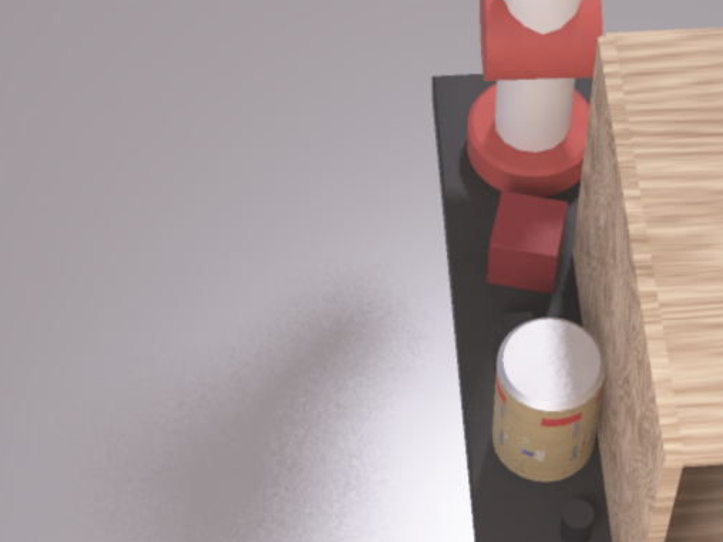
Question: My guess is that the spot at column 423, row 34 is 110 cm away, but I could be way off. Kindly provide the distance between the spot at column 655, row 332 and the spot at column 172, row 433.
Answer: 104 cm

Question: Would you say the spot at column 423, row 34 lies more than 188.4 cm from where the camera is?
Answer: yep

